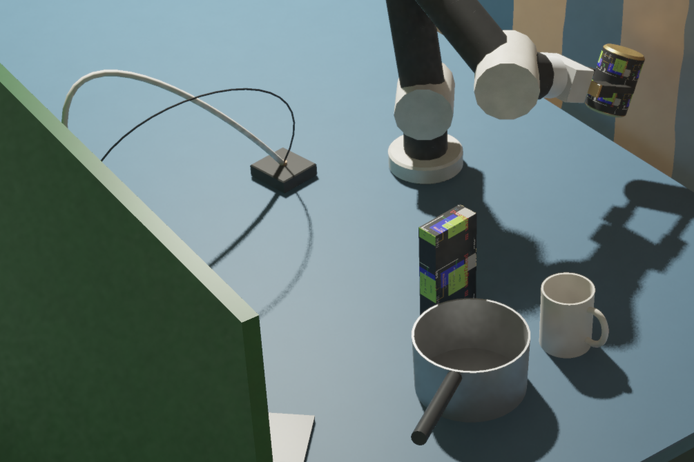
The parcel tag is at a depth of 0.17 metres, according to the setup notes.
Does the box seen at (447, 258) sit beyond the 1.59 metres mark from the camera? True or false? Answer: true
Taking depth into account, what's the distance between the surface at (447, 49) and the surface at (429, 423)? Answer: 1.26 metres
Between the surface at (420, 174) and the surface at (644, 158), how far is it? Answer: 0.42 metres
